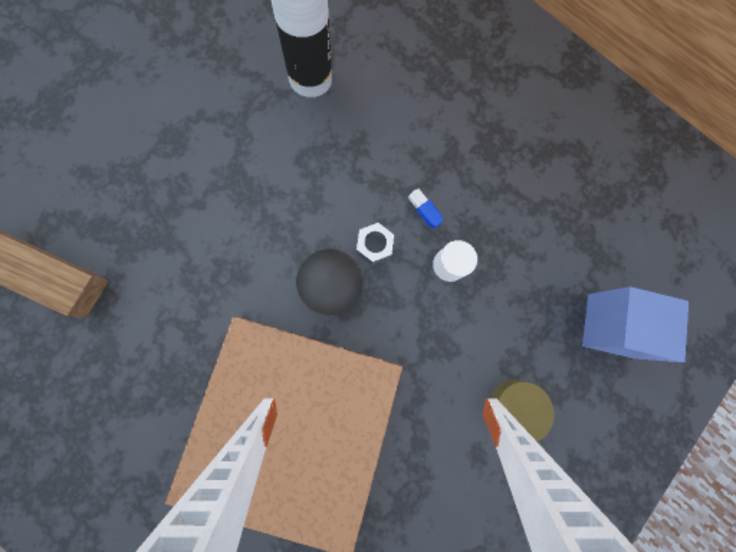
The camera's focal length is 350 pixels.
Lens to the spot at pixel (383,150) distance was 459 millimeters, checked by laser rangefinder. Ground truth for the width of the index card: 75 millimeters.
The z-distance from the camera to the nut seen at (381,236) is 428 millimeters.
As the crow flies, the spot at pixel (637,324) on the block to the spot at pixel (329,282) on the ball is 327 millimeters.
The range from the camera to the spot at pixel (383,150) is 459 millimeters.
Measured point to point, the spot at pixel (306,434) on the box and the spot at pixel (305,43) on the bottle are 421 millimeters apart.
